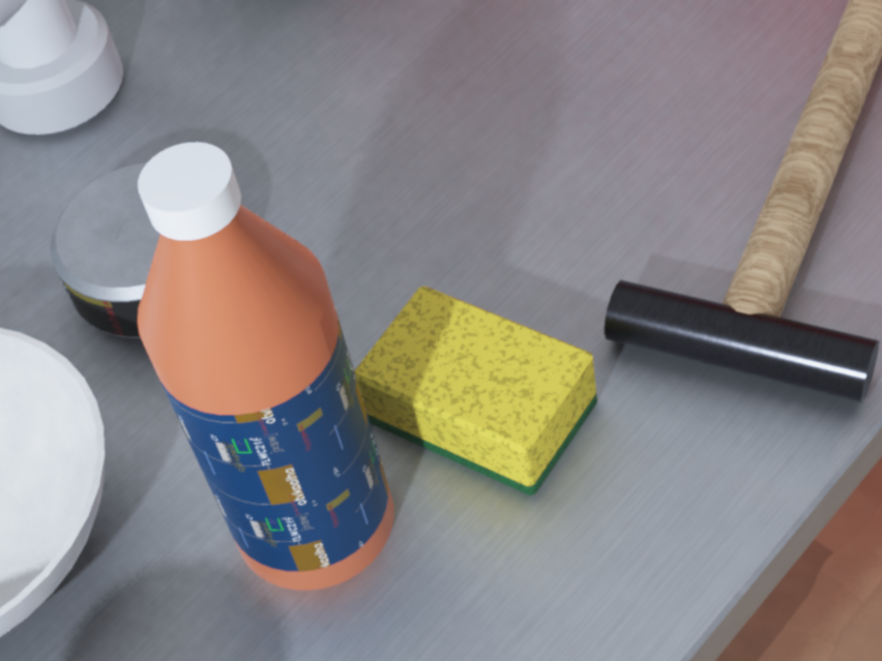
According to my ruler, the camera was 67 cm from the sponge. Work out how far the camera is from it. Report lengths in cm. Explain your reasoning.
Depth = 67.0 cm, as given
So the depth is 67.0 cm.
